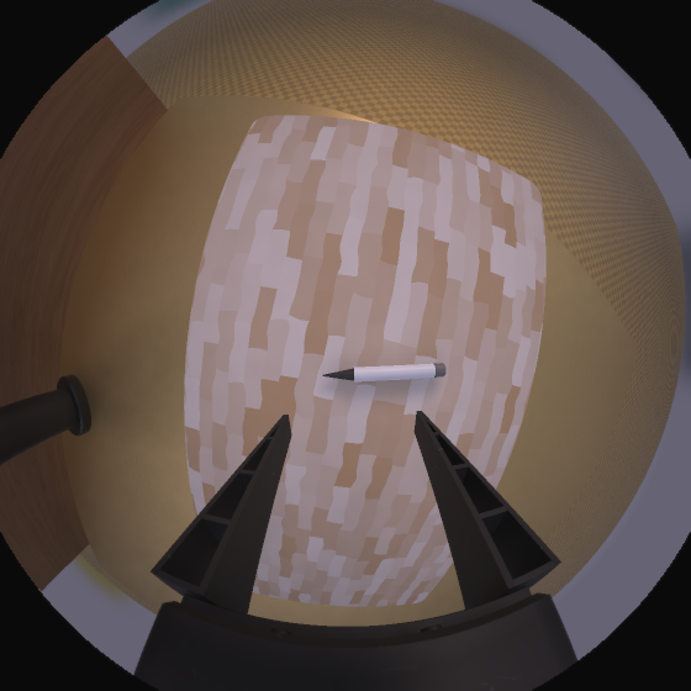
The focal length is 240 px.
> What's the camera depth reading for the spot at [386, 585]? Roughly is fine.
22 centimeters.
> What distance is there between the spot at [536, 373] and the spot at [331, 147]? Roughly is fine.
31 centimeters.
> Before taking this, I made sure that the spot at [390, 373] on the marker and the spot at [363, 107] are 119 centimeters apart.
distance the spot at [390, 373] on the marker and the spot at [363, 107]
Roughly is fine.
119 centimeters.
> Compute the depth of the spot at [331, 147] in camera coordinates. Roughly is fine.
18 centimeters.
